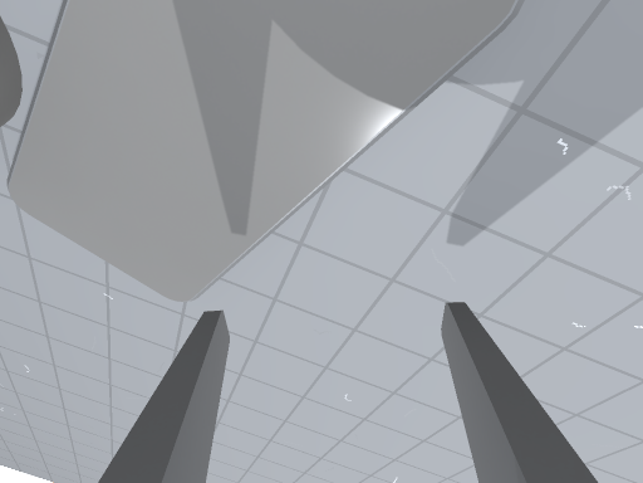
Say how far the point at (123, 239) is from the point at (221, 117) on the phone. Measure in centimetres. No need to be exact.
7 cm.
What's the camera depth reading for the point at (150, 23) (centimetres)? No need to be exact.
9 cm.
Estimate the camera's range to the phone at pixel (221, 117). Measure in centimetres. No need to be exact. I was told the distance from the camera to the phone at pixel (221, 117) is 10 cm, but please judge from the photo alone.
11 cm.
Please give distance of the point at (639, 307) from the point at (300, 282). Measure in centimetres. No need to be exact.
11 cm.
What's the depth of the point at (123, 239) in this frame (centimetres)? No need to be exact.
14 cm.
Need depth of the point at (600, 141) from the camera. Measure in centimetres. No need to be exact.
10 cm.
